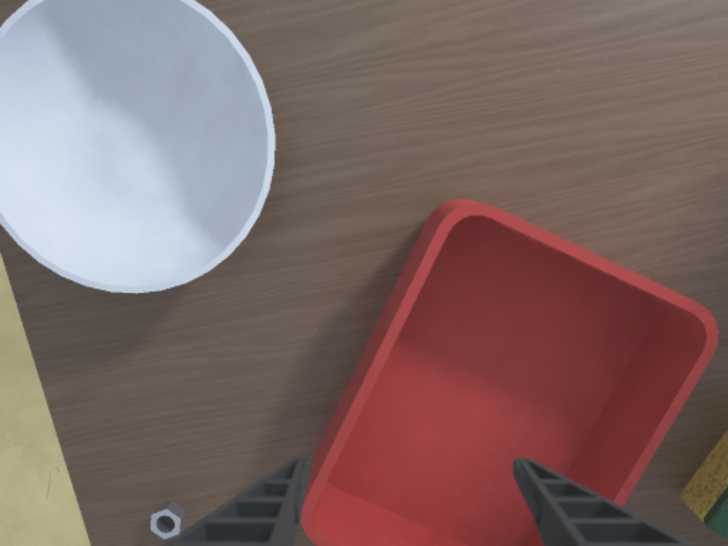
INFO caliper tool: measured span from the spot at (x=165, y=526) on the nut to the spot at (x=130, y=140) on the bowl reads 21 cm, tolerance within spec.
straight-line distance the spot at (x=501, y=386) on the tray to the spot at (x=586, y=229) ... 9.2 cm
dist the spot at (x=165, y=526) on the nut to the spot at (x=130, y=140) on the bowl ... 21 cm
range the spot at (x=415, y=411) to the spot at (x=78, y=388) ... 18.2 cm
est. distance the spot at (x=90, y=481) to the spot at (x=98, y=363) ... 6.9 cm
